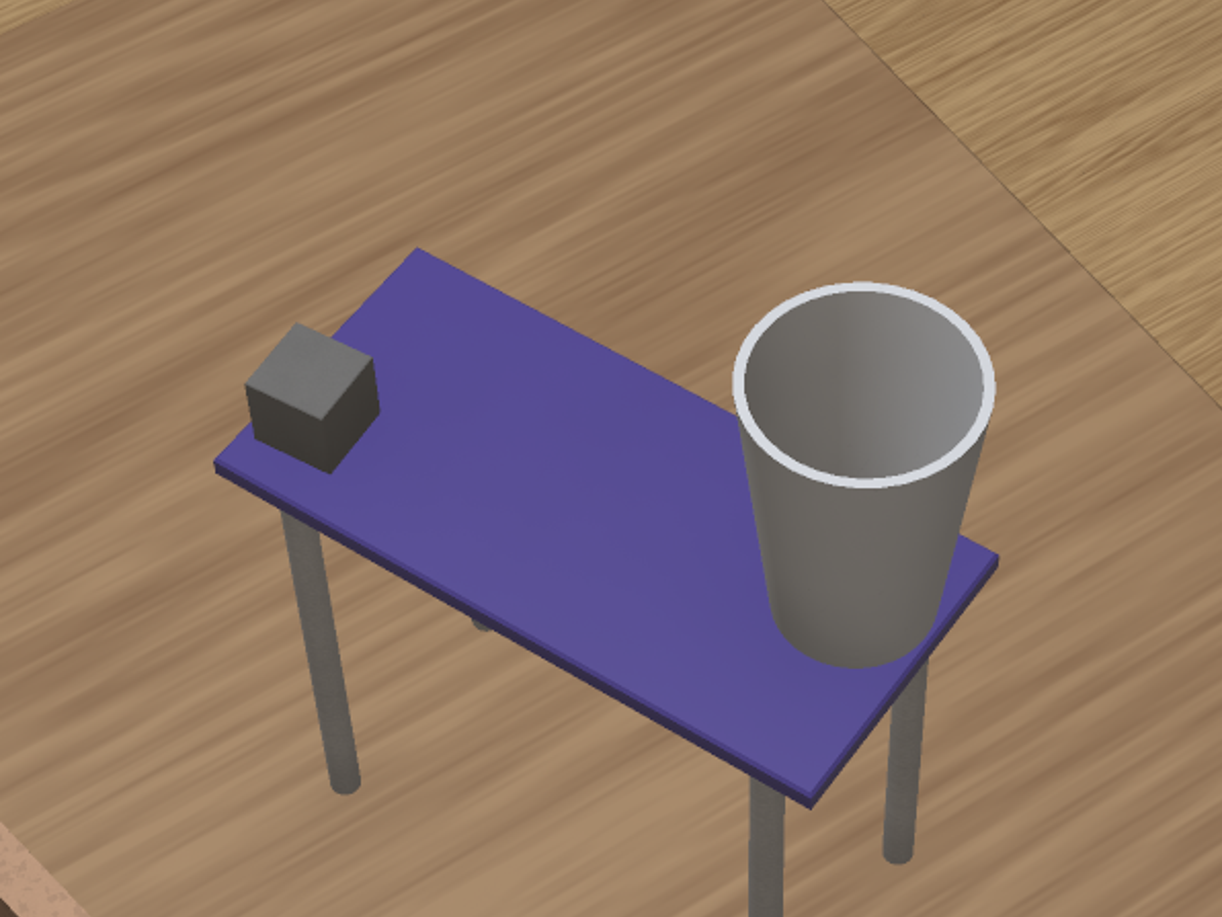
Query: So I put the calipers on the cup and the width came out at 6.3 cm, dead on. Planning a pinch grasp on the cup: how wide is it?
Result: It's 6.3 cm, as stated.
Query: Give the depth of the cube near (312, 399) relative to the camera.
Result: 97.9 cm.
